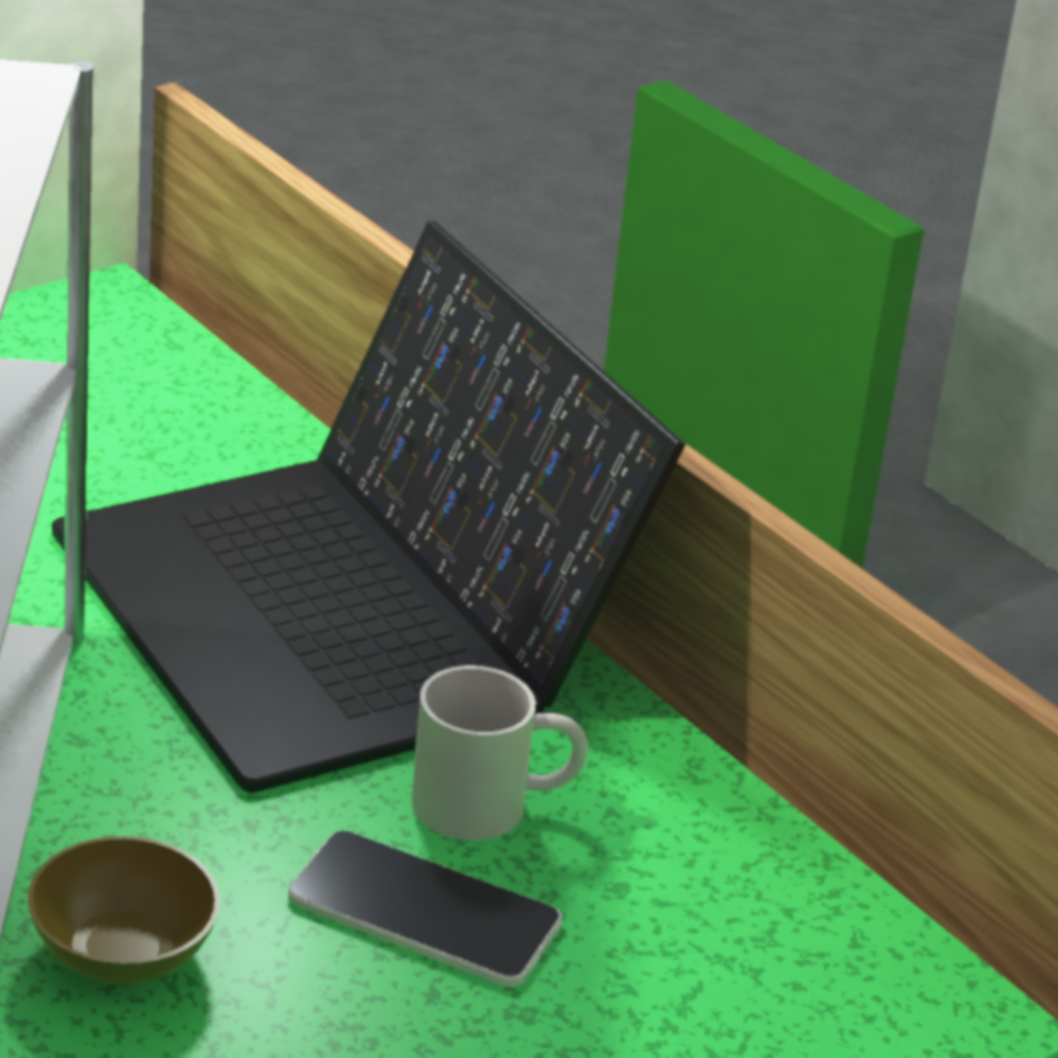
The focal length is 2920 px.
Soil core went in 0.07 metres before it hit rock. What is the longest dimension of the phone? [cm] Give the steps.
Depth ≈ 178.4 cm
Edges: (308, 863), (542, 951)
Apparent size = √((542 - 308)² + (951 - 863)²) = 250 px
Actual size = depth × apparent size / focal length = 178.4 × 250 / 2920 = 15.3 cm
